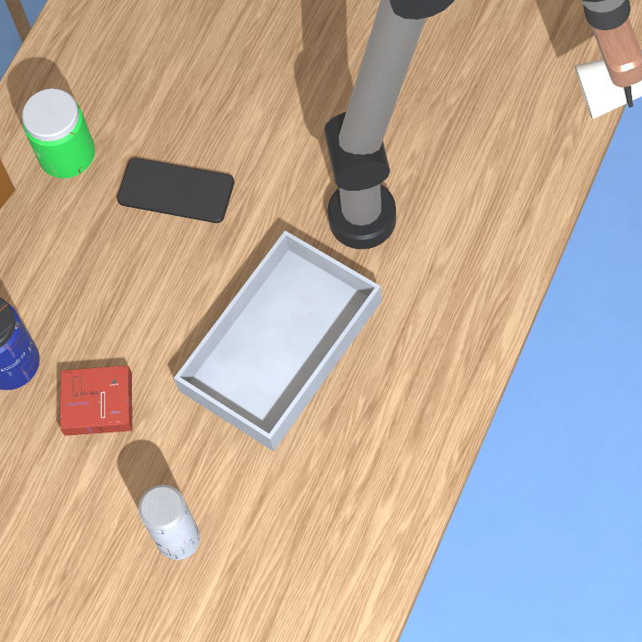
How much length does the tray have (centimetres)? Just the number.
24

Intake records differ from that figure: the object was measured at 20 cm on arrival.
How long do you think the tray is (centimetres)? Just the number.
20

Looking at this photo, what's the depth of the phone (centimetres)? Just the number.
169

